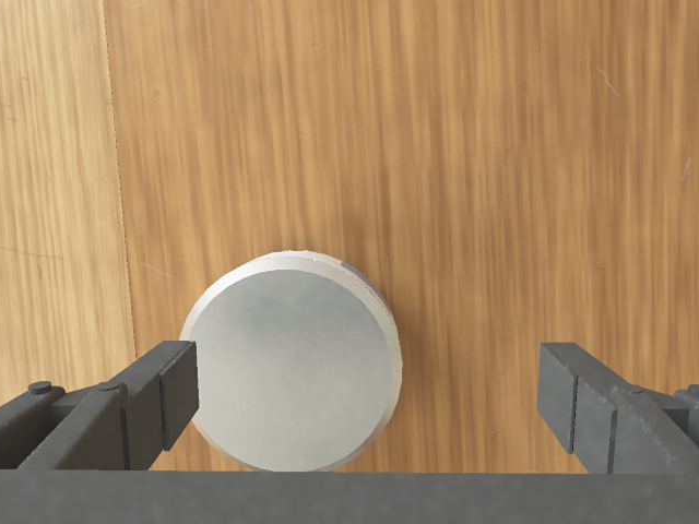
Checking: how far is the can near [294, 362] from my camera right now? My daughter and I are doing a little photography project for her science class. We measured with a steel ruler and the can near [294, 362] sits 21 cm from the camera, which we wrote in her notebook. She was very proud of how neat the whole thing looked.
21 cm
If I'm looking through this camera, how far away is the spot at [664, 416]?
~11 cm
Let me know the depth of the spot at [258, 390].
~21.2 cm
